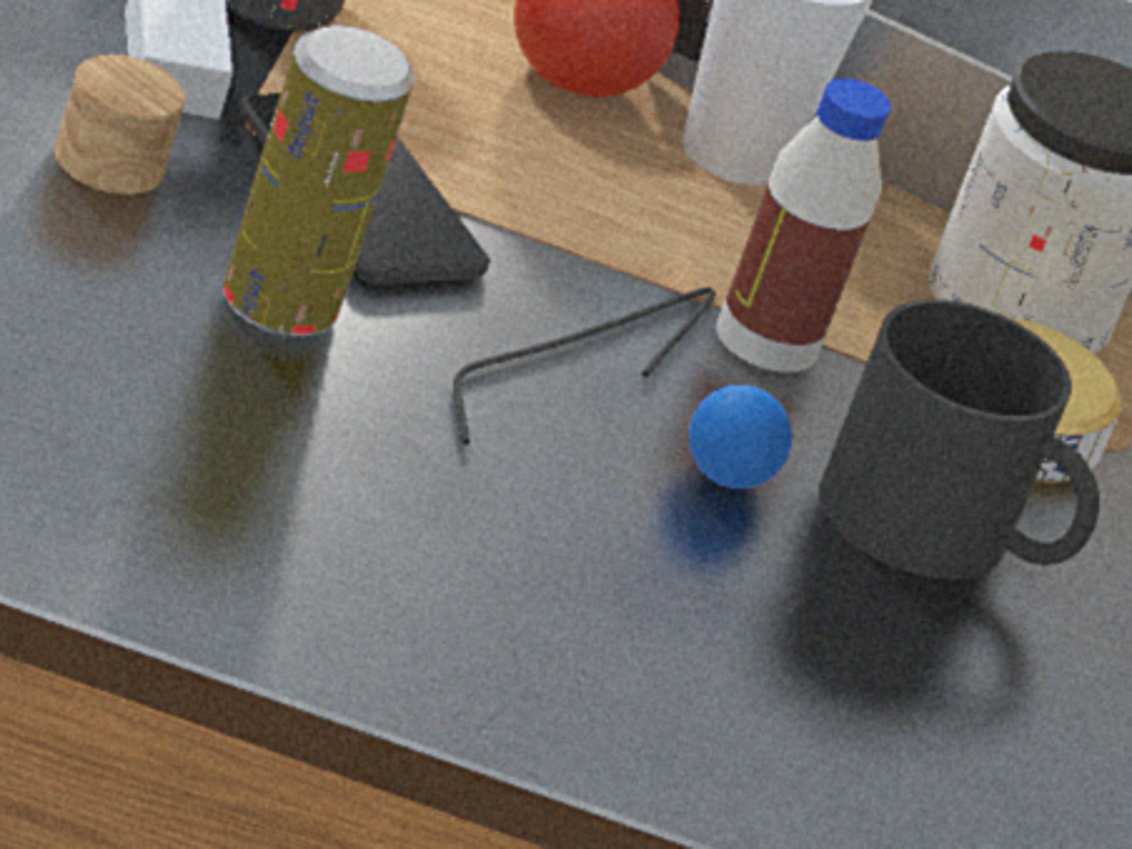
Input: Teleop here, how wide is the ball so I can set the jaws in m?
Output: Approximately 0.04 meters.
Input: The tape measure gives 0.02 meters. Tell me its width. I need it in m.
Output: 0.02 meters.
